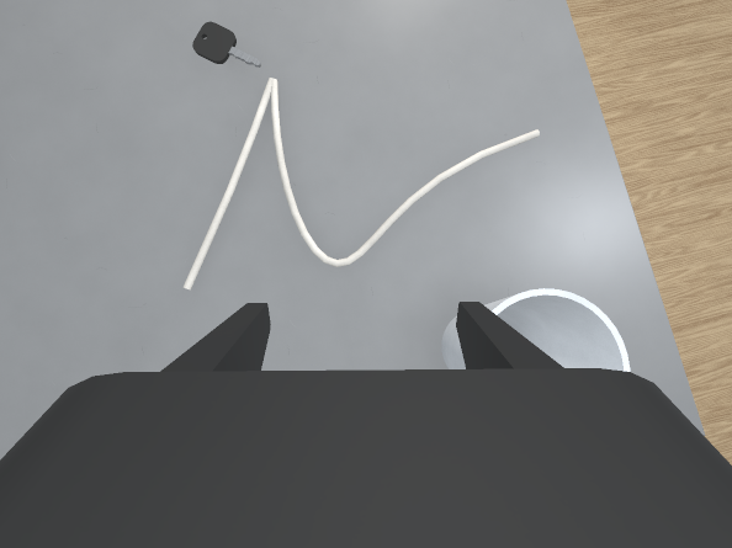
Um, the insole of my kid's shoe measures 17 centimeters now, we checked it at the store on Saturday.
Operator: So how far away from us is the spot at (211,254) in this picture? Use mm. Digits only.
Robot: 265
